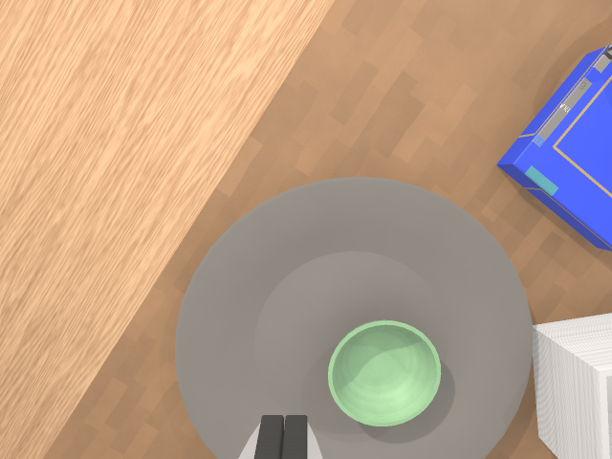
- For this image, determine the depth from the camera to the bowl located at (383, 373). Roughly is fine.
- I'd say 29 cm.
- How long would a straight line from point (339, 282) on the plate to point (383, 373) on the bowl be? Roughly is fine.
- They're about 8 cm apart.
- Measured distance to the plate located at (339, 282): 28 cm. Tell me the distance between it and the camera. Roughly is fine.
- It's 28 cm away.
